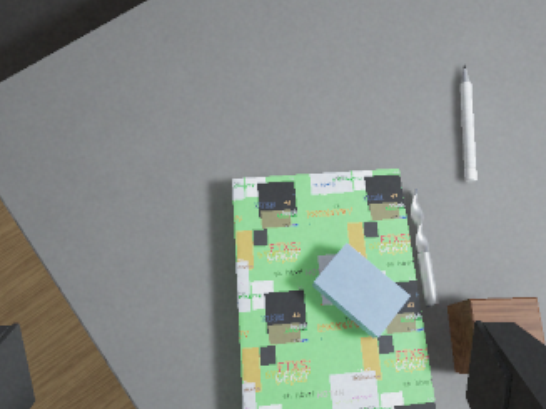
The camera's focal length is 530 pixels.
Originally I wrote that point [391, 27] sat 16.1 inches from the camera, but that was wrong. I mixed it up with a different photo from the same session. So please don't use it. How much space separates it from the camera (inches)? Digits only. 20.4
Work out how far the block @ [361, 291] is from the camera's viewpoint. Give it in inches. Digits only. 15.8
